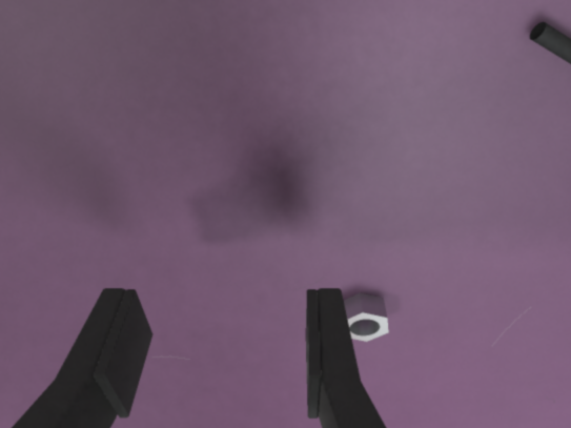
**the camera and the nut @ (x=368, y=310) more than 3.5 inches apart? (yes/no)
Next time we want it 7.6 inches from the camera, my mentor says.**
yes

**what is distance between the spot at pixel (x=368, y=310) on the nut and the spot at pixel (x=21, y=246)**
Around 4.5 inches, point to point.

